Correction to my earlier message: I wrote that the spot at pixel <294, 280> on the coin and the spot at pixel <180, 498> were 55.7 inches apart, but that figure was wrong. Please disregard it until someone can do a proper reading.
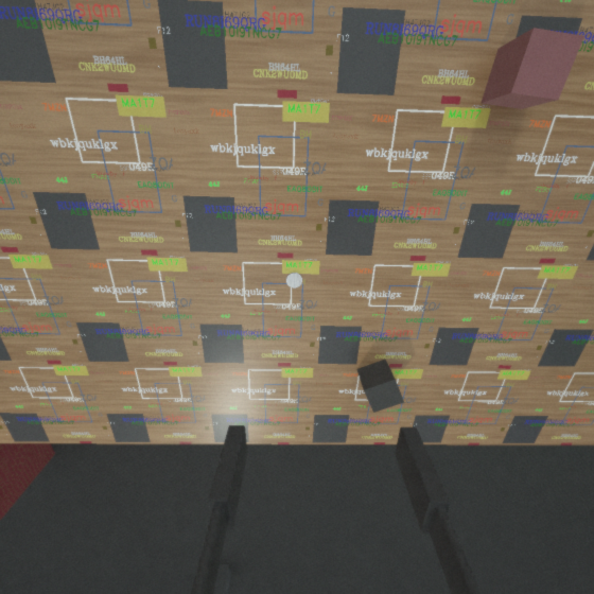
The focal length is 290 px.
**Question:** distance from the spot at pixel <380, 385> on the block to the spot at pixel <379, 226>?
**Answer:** It comes to 8.1 inches.

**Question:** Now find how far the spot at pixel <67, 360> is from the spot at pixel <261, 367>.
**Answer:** Somewhere around 10.8 inches.

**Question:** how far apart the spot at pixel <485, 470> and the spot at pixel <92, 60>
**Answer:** 84.6 inches

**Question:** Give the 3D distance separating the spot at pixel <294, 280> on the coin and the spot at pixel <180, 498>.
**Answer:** I'd say 72.7 inches.

